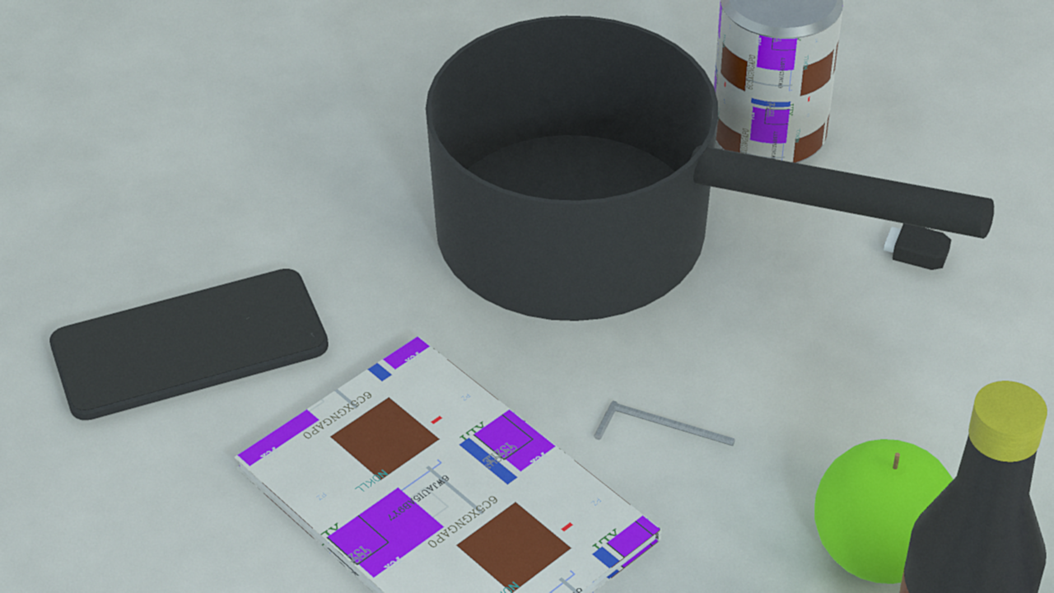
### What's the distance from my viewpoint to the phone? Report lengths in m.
That's 1.209 m.

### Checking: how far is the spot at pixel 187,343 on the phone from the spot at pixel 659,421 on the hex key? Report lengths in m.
Close to 0.274 m.

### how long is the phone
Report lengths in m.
Approximately 0.15 m.

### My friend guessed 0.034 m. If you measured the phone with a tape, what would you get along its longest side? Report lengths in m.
close to 0.15 m

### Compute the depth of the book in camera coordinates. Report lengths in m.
Close to 1.13 m.

